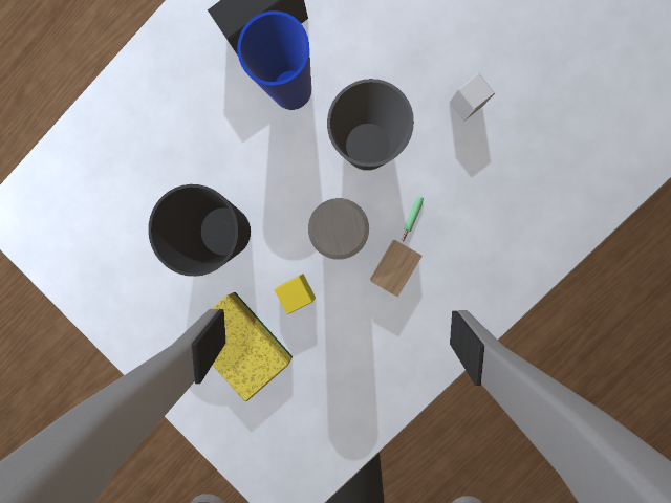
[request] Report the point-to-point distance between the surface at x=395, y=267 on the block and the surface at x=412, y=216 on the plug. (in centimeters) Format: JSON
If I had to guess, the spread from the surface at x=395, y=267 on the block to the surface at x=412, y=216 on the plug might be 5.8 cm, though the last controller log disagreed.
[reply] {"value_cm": 6.5}
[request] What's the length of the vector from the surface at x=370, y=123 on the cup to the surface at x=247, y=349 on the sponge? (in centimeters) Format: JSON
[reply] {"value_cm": 30}
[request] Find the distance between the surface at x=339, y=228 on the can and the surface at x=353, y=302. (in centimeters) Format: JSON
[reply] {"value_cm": 16}
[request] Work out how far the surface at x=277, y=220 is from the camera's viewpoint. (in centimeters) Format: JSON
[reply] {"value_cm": 46.4}
